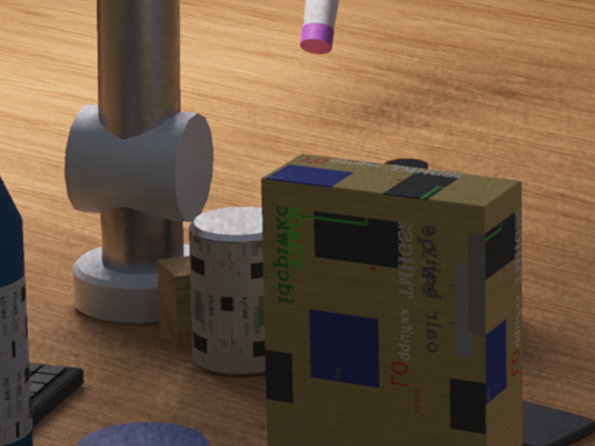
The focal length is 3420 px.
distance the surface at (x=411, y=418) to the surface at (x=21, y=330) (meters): 0.27
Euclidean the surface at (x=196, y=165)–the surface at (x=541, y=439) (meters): 0.41
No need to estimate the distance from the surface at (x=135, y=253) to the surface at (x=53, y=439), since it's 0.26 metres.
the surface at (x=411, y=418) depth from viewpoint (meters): 2.18
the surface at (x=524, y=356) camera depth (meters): 2.51
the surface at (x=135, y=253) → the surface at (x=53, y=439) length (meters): 0.26
